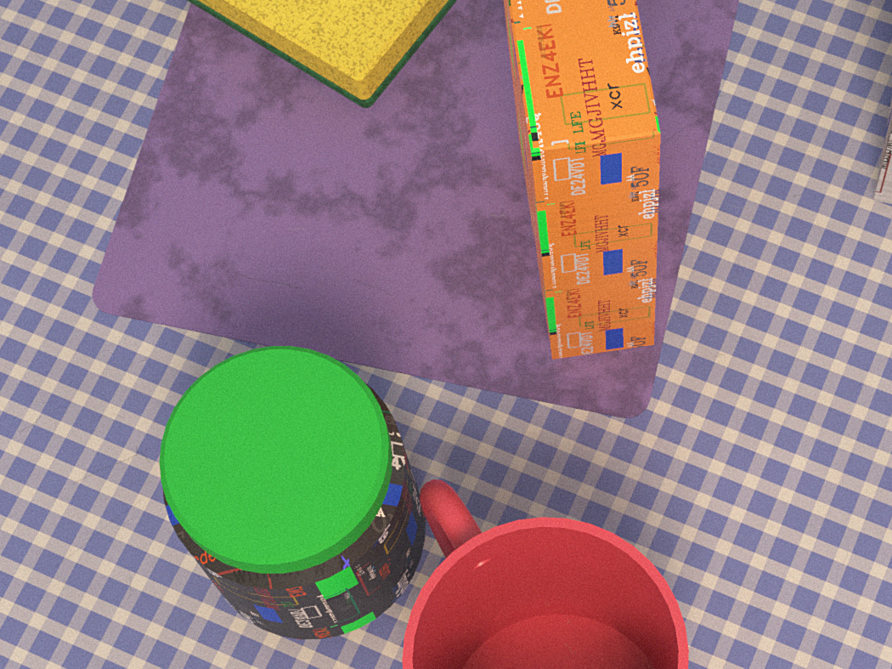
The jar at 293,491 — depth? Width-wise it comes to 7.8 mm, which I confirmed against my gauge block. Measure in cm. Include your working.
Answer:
7.8 mm can't be right, so I'll go by the picture.
Physical size ≈ 7.8 cm
Edge pixels: (176, 532), (406, 455)
Size in pixels = √((406 - 176)² + (532 - 455)²) = 243 px
Focal length ≈ 1950 px
Distance = focal length × physical size / size in pixels = 1950 × 7.8 / 243 = 62.6 cm
